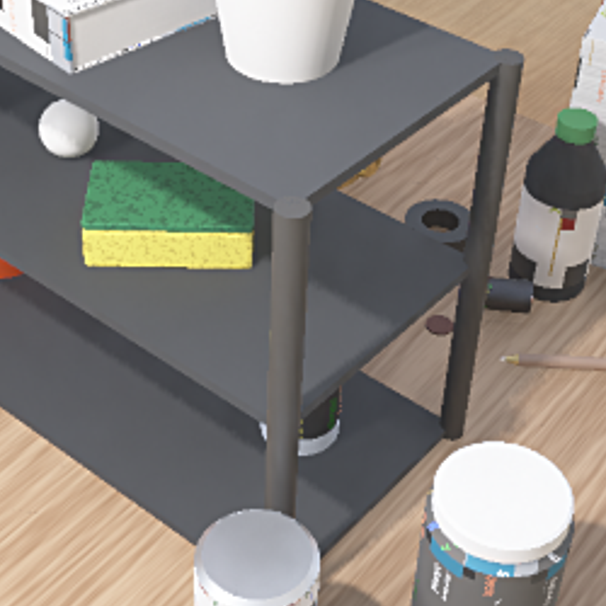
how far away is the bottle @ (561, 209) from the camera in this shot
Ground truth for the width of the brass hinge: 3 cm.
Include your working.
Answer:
Actual span: about 5.8 cm
Opposite edges: (523, 196), (599, 212)
Span in pixels = sqrt((599 - 523)^2 + (212 - 196)^2) = 78 px
Focal length: about 1300 px
Distance from the camera = focal length * actual span / span in pixels = 1300 * 5.8 / 78 = 96.7 cm
